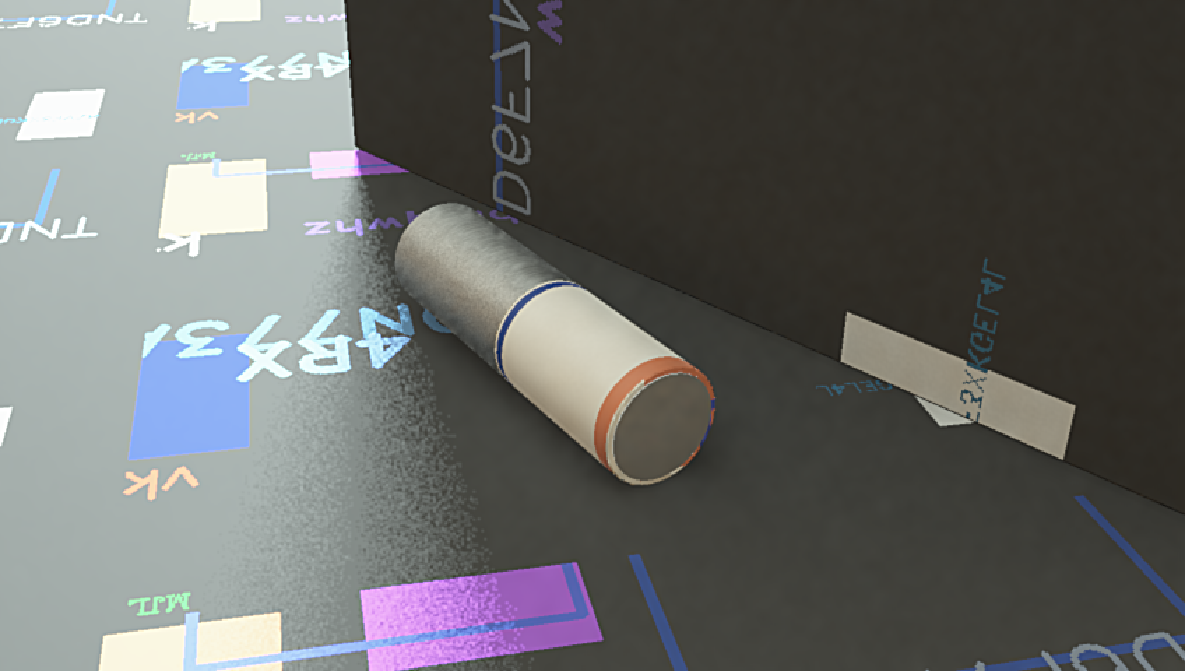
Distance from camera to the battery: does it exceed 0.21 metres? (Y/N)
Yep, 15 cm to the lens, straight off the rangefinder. N
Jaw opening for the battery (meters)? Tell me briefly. The span of the battery from edge to edge is 0.014 metres.
